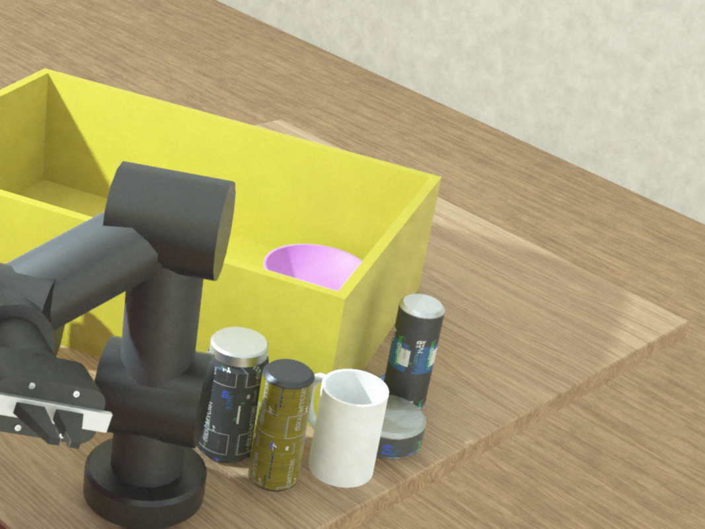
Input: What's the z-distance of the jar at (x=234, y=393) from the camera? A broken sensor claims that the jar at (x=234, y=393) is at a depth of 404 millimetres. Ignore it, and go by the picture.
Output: 1314 millimetres
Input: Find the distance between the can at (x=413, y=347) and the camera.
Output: 1457 millimetres
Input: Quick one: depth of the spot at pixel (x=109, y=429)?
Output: 1219 millimetres
